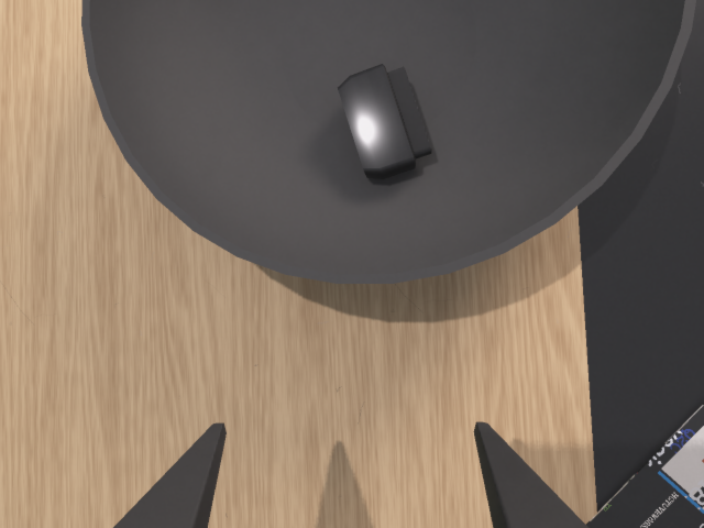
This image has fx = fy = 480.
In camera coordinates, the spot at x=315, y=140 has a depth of 7.8 in.
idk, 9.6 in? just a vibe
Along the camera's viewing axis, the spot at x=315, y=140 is 7.8 in out.
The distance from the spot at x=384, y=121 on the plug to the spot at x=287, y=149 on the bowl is 1.7 in.
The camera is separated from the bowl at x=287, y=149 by 7.8 in.
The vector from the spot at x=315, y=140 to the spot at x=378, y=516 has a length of 6 in.
